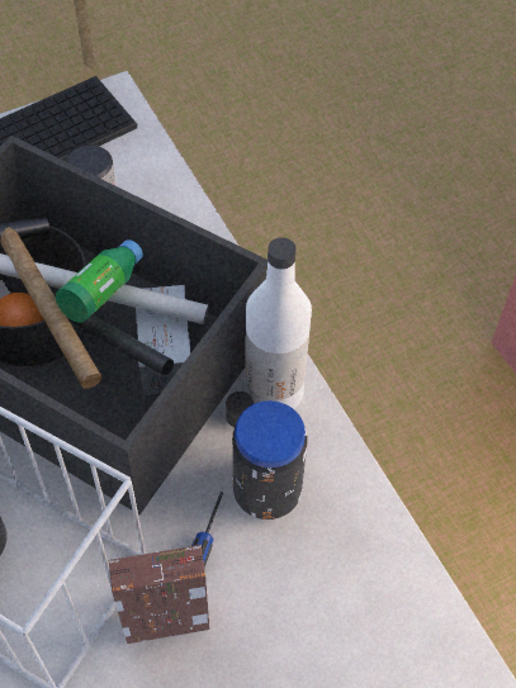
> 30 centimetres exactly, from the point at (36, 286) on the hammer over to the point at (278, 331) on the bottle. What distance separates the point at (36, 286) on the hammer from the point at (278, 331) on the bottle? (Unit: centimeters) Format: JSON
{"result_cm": 30}
